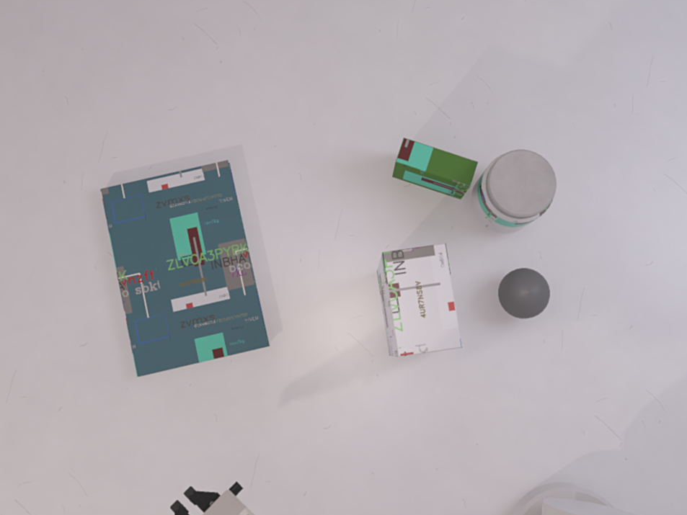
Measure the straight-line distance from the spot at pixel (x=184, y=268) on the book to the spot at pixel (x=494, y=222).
Around 35.4cm.
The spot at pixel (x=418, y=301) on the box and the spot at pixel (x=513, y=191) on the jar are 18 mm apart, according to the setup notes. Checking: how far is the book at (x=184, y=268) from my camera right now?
85.1cm, roughly.
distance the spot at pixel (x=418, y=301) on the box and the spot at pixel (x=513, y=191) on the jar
18 mm can't be right. It looks like about 17.5cm.
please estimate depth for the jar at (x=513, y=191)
I'd estimate 77cm.
